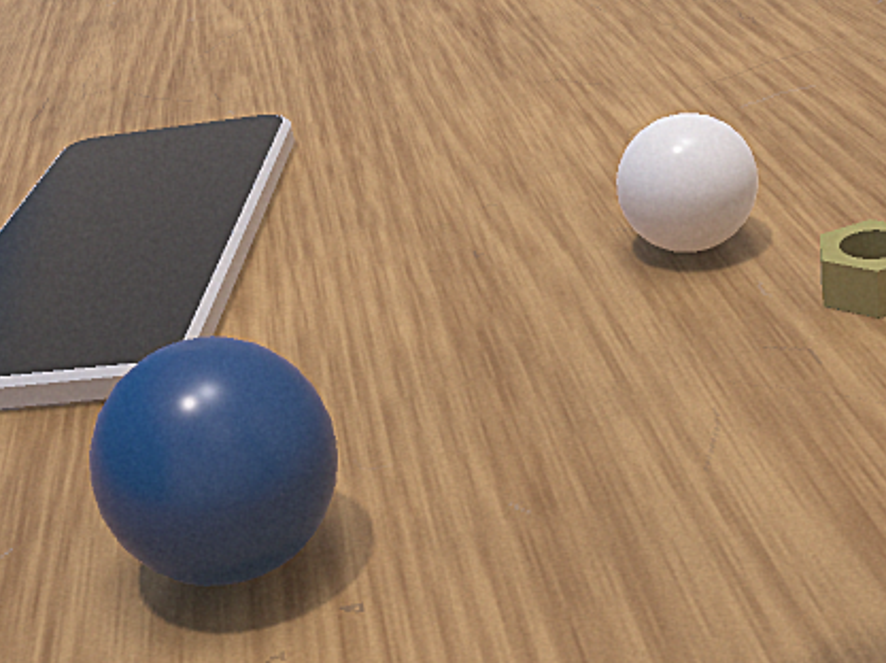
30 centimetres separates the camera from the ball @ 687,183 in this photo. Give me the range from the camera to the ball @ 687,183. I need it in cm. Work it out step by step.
Distance ~ 30.0 cm (your figure)
So the depth is 30.0 cm.
